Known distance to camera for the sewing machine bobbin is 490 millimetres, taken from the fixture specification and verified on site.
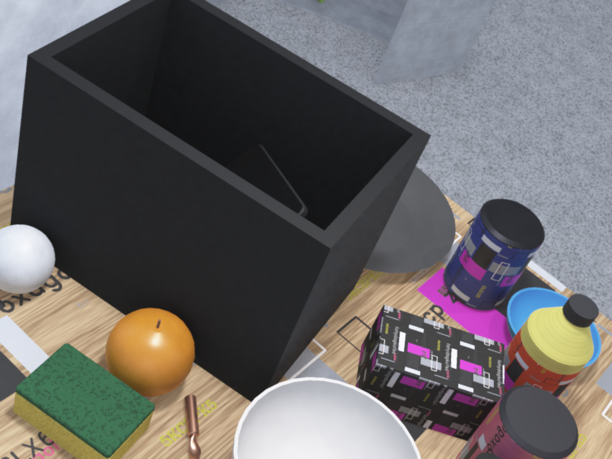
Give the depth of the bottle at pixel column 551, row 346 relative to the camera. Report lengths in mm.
859
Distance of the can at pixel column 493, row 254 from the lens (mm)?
968
